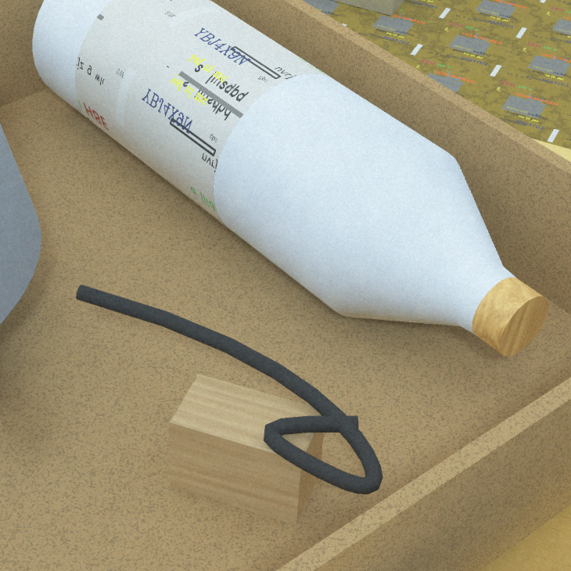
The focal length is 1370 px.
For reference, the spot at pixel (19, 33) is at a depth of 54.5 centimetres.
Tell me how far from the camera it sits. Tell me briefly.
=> 54.5 centimetres, as you mentioned.
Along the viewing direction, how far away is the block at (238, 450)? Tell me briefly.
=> The depth is 38.6 centimetres.
